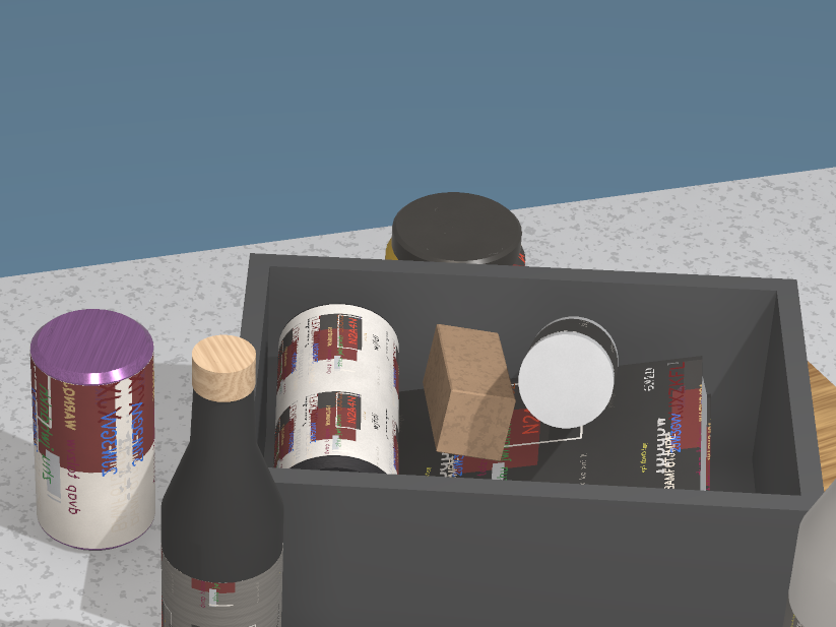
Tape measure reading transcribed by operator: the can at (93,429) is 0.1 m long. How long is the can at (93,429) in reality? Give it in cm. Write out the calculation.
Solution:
Physical size ≈ 10.0 cm (from the question)
So the length is 10.0 cm.
